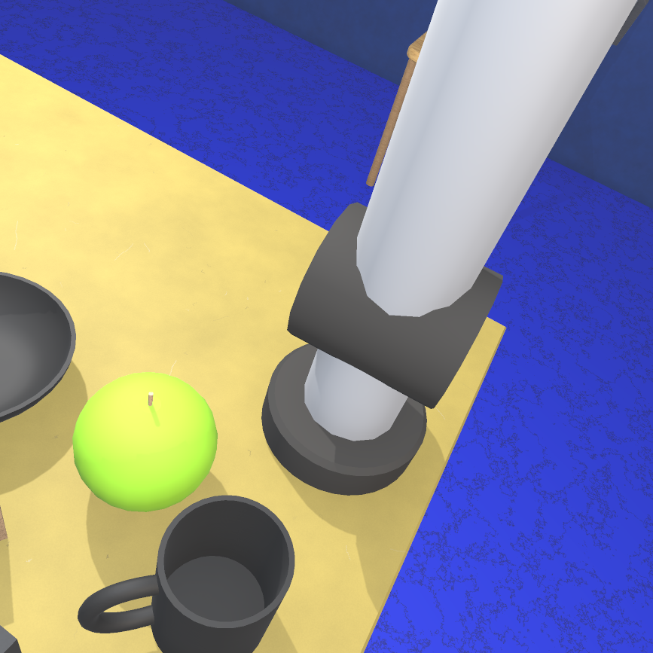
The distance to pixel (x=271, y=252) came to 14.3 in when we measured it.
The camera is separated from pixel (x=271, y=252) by 14.3 in.
